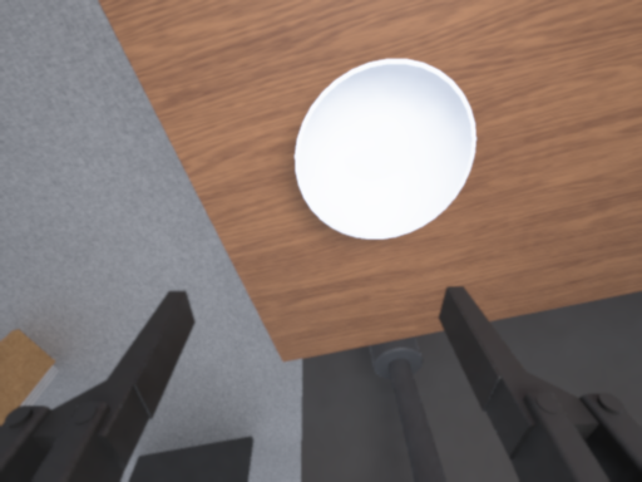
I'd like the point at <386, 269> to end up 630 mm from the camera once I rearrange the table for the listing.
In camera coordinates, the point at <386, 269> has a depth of 463 mm.
